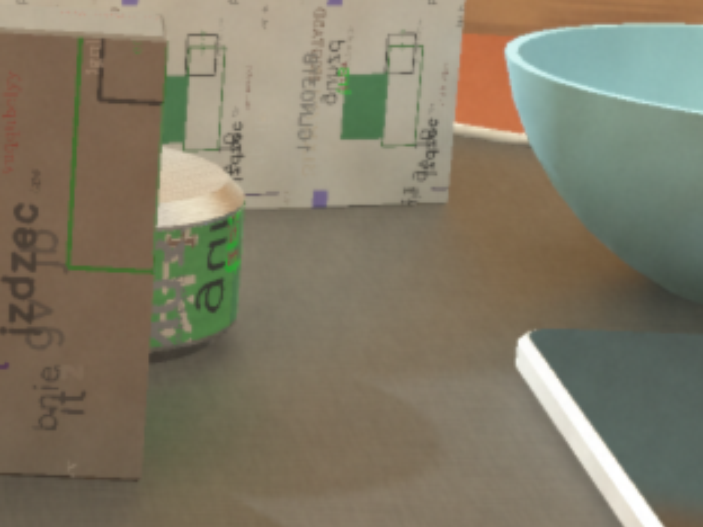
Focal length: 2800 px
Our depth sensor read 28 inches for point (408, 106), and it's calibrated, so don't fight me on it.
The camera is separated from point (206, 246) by 22 inches.
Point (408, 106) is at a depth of 28 inches.
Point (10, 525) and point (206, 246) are 4 inches apart.
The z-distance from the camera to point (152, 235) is 19 inches.
